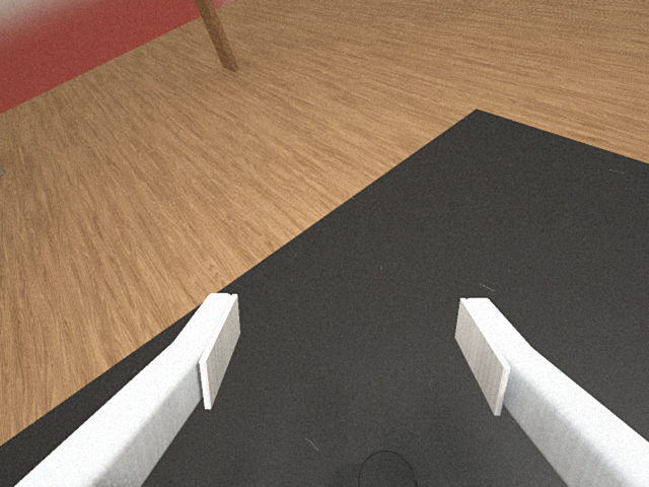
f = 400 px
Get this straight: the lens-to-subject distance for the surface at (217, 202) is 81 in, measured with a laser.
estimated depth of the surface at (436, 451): 14.5 in
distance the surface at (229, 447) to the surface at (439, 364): 9.3 in
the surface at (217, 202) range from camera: 81 in
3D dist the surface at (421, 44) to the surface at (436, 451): 112.7 in
